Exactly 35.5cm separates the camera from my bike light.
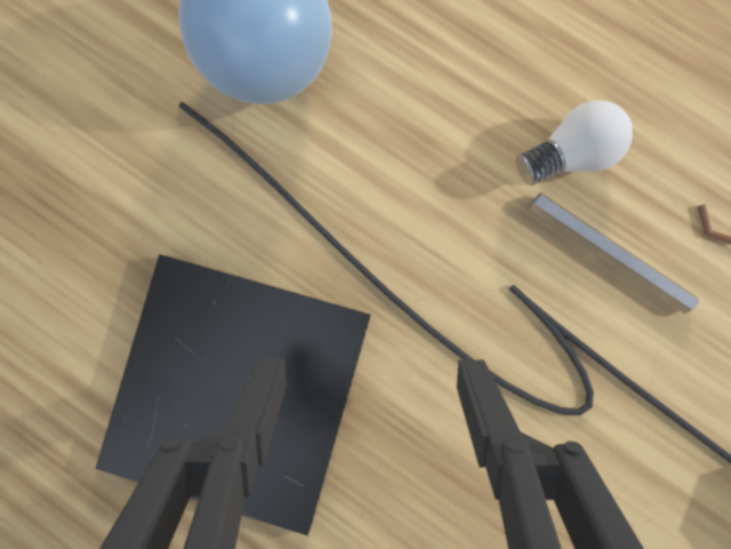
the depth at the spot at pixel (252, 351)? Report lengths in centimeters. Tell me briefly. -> About 21.5cm.
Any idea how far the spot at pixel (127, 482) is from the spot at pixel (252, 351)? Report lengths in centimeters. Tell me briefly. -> roughly 7.9cm
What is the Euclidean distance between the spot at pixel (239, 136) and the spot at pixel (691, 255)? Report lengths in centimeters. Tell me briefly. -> Estimated: 19.6cm.
